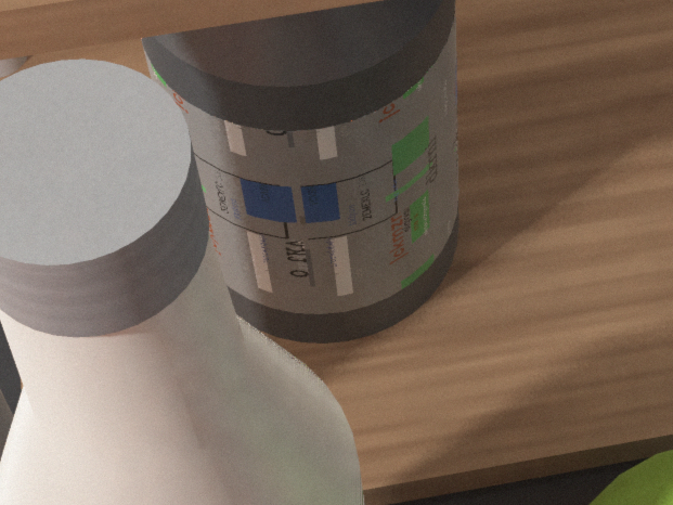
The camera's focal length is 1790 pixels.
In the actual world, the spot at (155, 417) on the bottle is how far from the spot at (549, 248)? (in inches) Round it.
9 inches
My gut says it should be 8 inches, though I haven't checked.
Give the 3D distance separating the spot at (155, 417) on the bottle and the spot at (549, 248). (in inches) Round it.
9 inches
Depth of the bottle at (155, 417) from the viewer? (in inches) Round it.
10 inches
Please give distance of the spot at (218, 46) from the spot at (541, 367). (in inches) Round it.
5 inches
